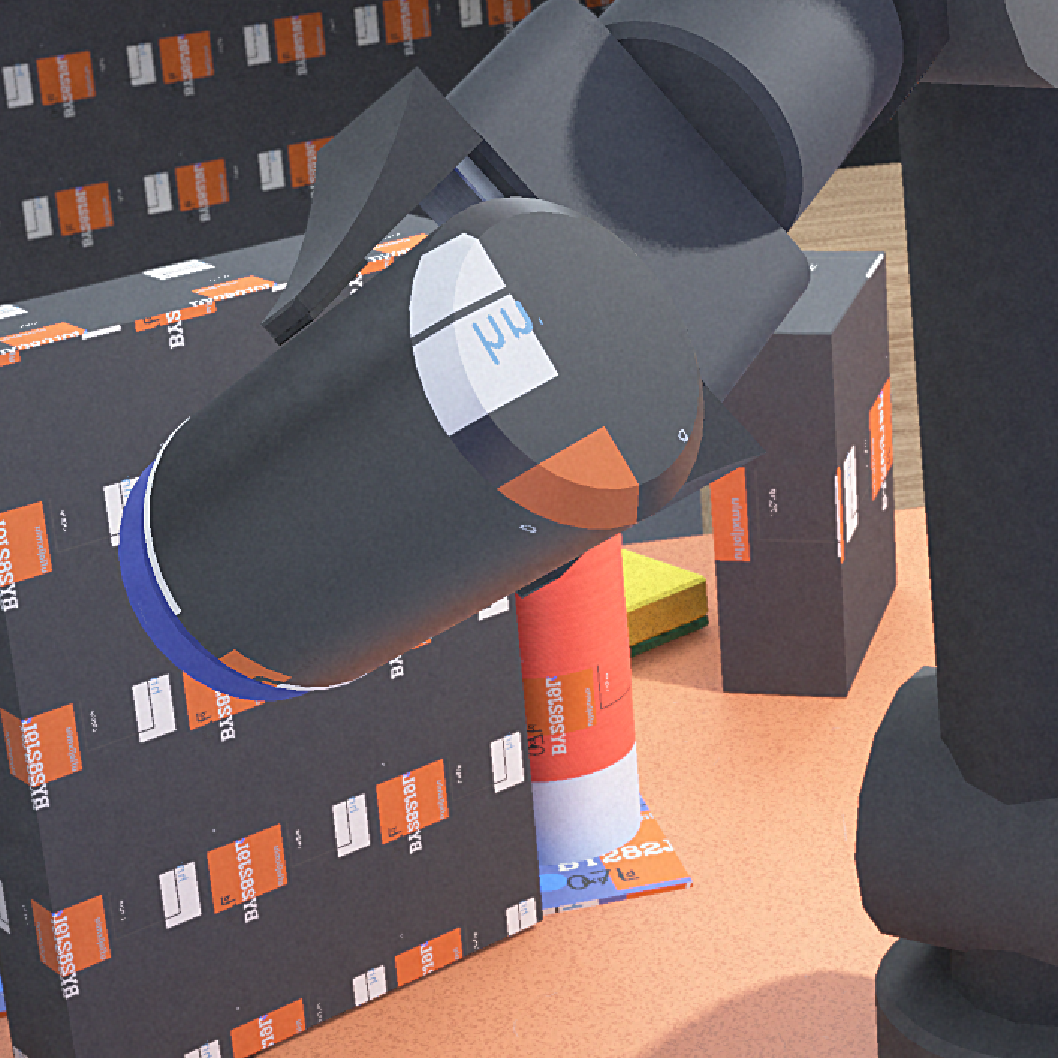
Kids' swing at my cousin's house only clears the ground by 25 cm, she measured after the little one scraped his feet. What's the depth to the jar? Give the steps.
Actual size ≈ 6.8 cm
Opposite edges: (306, 328), (506, 595)
Size in the image = √((506 - 306)² + (595 - 328)²) = 334 px
Focal length ≈ 2610 px
Distance = focal length · actual size / size in the image = 2610 · 6.8 / 334 = 53.1 cm
